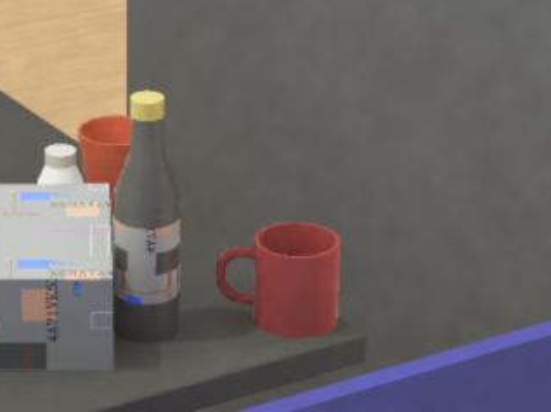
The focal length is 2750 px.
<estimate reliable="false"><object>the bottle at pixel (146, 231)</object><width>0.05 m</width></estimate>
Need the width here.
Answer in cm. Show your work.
Depth ≈ 248.9 cm
Opposite edges: (115, 217), (179, 217)
Apparent size = 179 - 115 = 64 px
Real size = depth * apparent size / focal length = 248.9 * 64 / 2750 = 5.8 cm
